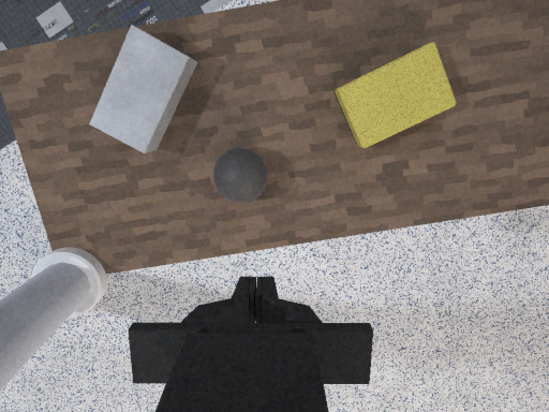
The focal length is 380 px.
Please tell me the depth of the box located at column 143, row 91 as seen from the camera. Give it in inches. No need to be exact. Looks like 16 in.
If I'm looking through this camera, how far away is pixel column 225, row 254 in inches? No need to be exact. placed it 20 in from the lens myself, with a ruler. That's 20 in.
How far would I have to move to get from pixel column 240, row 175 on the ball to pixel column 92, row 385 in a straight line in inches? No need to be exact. 16 in
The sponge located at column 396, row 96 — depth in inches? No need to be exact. 17 in.
